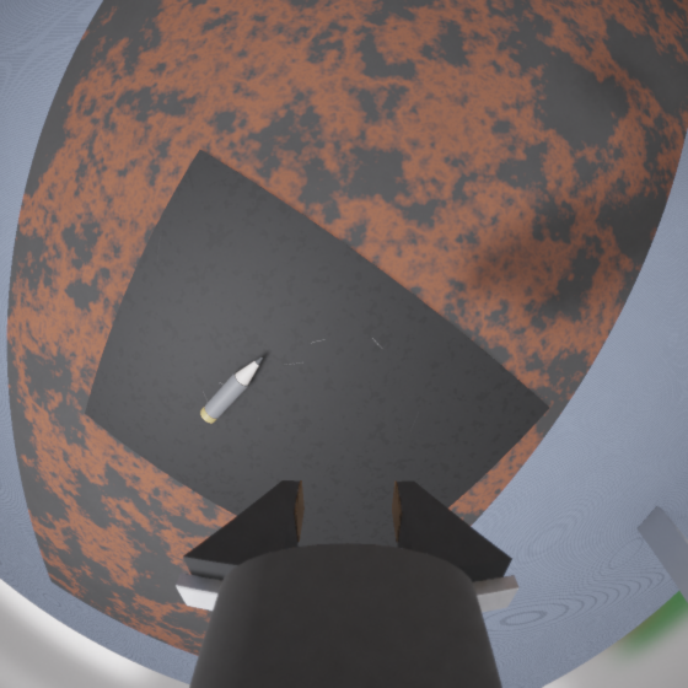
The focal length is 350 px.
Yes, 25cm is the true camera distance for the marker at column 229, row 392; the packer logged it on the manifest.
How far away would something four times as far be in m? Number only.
1
